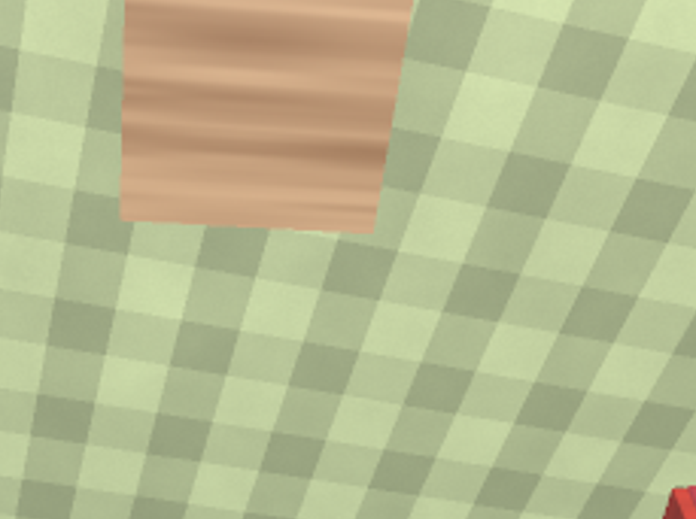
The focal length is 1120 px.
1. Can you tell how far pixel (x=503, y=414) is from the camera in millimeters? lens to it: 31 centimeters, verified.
310 mm
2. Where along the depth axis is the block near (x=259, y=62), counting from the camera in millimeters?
192 mm
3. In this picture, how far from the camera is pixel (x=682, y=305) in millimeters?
295 mm
